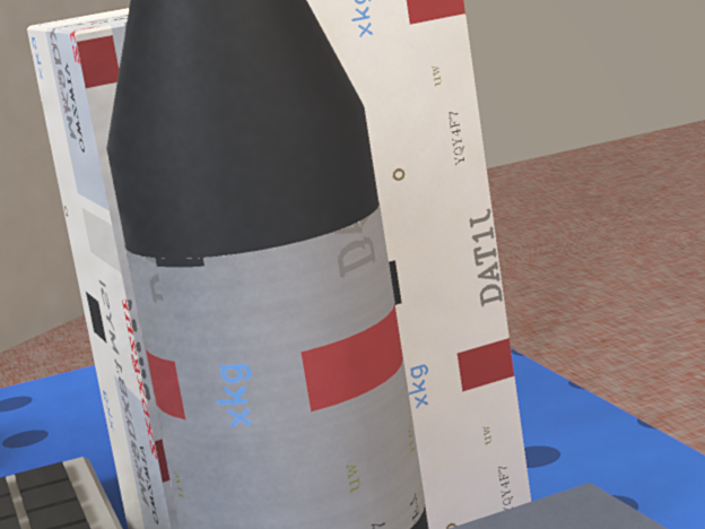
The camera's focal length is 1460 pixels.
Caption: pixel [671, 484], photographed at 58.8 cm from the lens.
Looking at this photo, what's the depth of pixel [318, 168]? 41.9 cm
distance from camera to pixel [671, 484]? 58.8 cm
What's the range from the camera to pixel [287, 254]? 41.9 cm
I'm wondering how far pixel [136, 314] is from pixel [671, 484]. 22.9 cm
